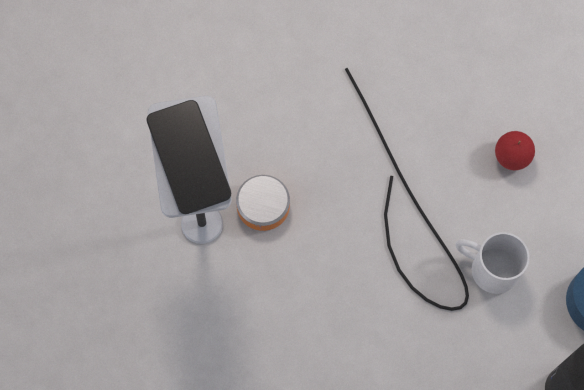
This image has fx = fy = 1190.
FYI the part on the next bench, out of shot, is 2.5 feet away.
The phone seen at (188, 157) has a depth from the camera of 5.2 feet.
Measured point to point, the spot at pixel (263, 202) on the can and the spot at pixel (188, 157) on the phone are 1 foot apart.
